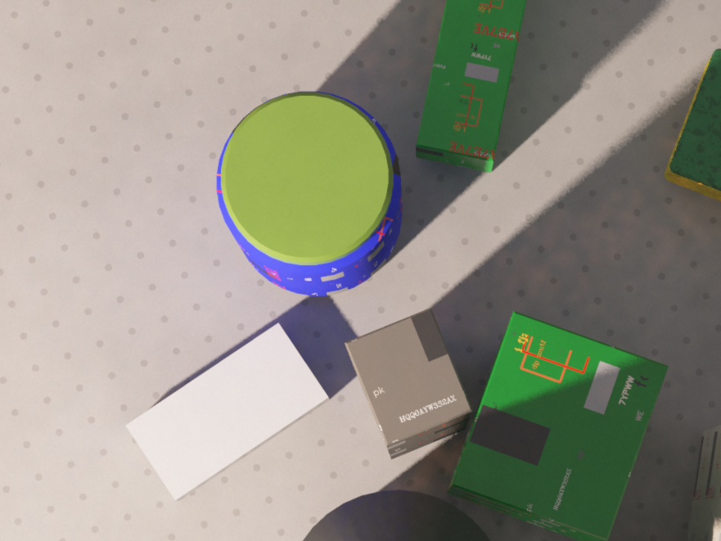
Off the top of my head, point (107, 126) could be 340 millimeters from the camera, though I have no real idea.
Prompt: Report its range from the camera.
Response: Approx. 1345 millimeters

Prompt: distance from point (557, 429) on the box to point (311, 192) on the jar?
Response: Approx. 161 millimeters

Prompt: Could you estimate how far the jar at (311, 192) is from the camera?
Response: Approx. 1202 millimeters

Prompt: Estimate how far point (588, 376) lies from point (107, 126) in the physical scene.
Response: Approx. 326 millimeters

